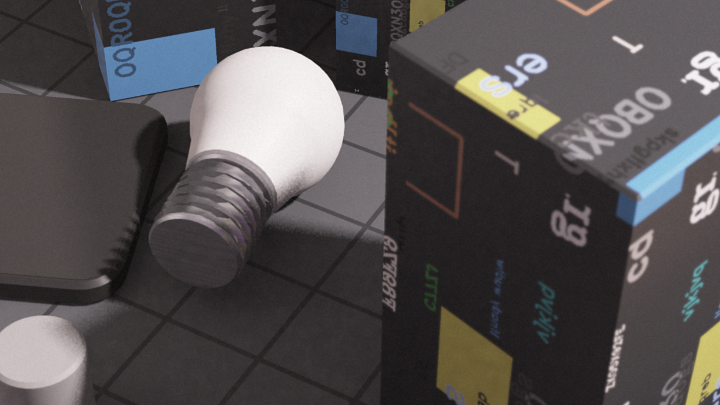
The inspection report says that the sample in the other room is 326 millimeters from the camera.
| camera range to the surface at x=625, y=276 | 288 millimeters. |
